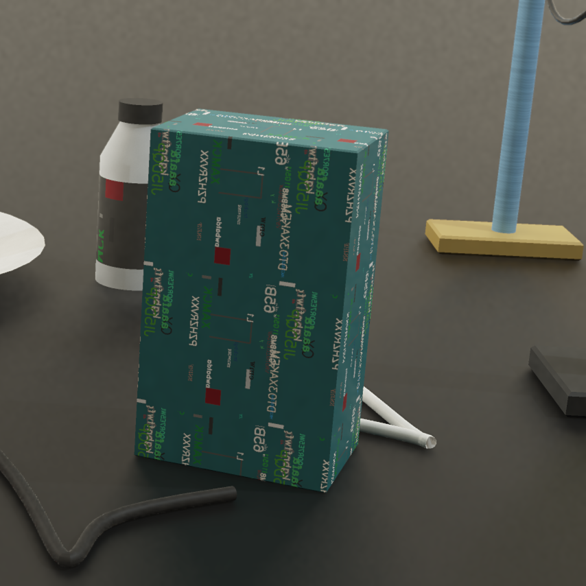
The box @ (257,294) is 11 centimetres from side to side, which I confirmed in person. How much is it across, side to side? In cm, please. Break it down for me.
Actual size ≈ 11.0 cm (given)
No estimate is needed, so the answer is 11.0 cm.
